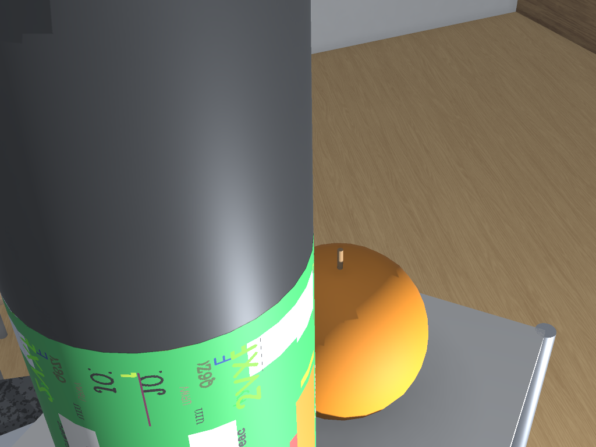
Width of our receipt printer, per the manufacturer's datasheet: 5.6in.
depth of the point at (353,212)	99.5in
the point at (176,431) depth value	7.6in
